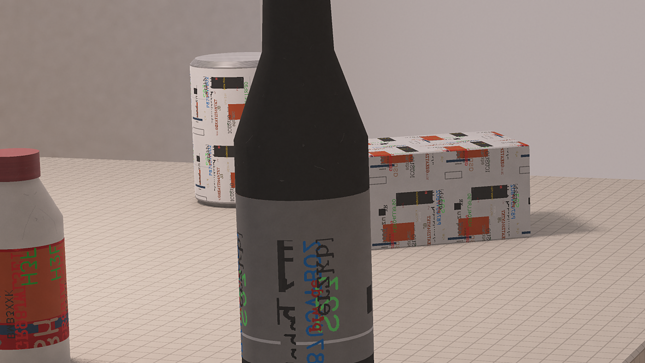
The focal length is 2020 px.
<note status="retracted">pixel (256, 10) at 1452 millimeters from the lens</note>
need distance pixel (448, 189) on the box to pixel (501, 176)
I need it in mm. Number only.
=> 38
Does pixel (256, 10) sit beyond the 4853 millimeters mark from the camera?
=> yes
